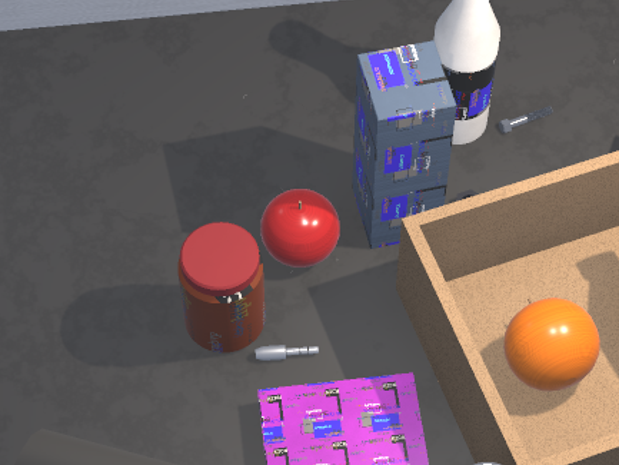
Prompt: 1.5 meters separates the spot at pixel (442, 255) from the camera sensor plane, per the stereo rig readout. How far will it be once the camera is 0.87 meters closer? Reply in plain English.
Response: That would be 0.63 meters.

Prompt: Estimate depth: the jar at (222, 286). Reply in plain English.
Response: The camera is 1.41 meters from the jar at (222, 286).

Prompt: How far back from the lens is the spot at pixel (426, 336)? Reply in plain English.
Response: The camera is 1.49 meters from the spot at pixel (426, 336).

